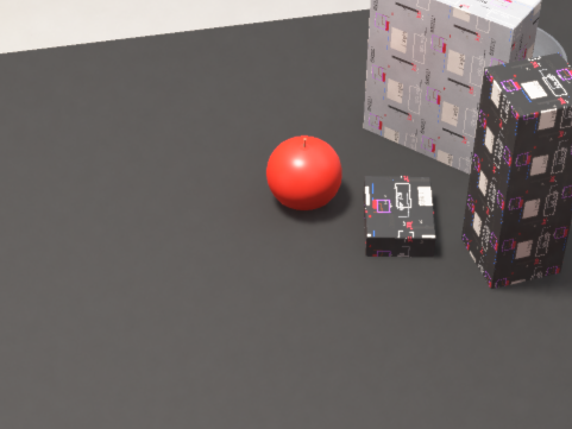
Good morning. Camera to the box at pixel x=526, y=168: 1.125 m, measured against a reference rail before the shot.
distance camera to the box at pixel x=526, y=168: 1.125 m.
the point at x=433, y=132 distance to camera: 1.333 m.
